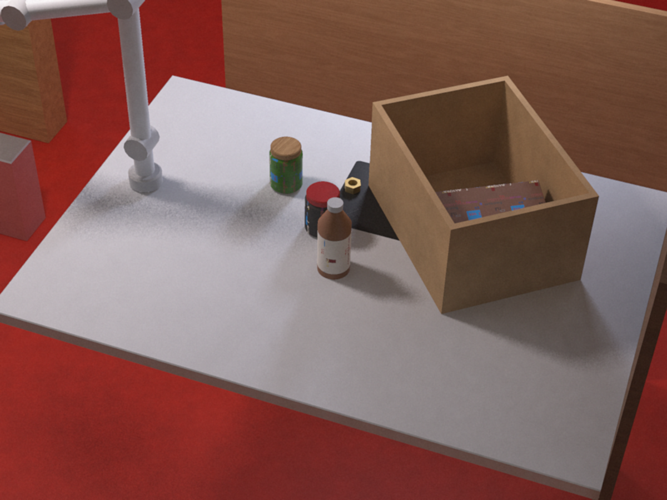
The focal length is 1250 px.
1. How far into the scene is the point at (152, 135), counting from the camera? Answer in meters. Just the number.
2.6
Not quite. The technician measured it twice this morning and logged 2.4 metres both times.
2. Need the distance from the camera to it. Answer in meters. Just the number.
2.4
